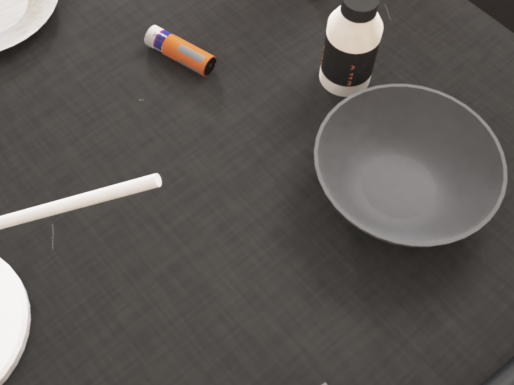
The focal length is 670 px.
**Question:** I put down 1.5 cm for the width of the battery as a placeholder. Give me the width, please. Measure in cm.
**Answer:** Roughly 2.1 cm

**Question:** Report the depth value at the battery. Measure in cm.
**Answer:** Roughly 61.7 cm

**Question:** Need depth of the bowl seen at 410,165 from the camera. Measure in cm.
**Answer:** Roughly 57 cm

